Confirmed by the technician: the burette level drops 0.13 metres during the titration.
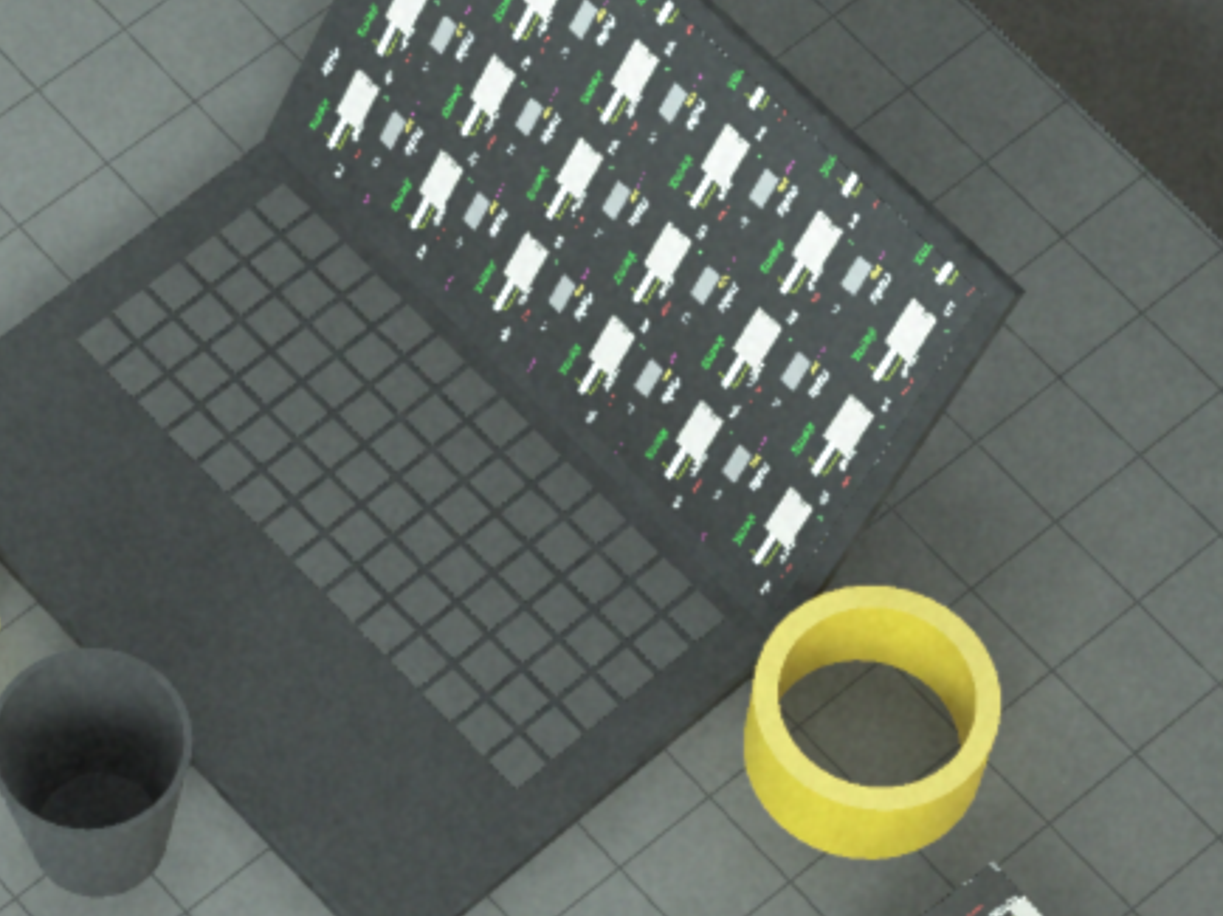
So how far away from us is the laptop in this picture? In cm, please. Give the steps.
Actual size ≈ 33.5 cm
Endpoints: (173, 687), (764, 48)
Size in pixels = √((764 - 173)² + (687 - 48)²) = 870 px
Focal length ≈ 4530 px
Distance from the camera = focal length × actual size / size in pixels = 4530 × 33.5 / 870 = 174.4 cm
